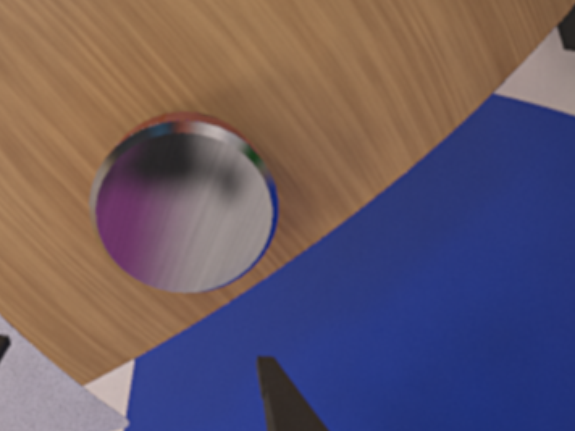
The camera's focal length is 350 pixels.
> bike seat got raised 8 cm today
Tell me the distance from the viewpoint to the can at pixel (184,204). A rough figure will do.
14 cm
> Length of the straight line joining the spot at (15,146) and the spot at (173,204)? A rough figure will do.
10 cm
